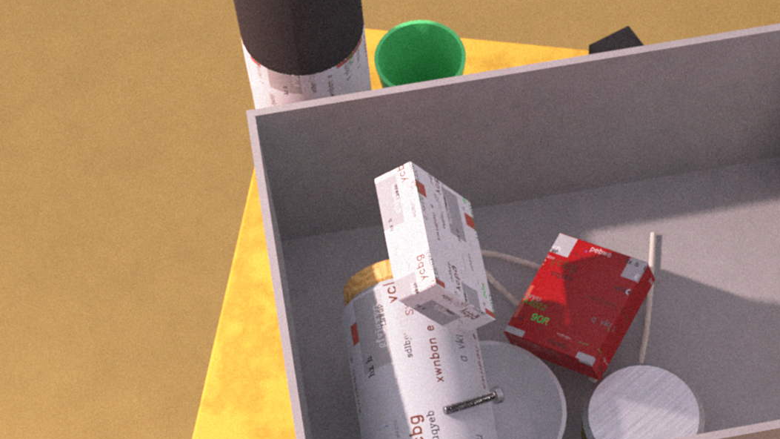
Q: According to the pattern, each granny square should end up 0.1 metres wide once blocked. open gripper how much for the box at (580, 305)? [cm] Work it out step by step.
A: Depth ≈ 135.8 cm
Opposite edges: (534, 278), (627, 329)
Size in pixels = √((627 - 534)² + (329 - 278)²) = 106 px
Focal length ≈ 1920 px
Actual size = depth × size in pixels / focal length = 135.8 × 106 / 1920 = 7.5 cm
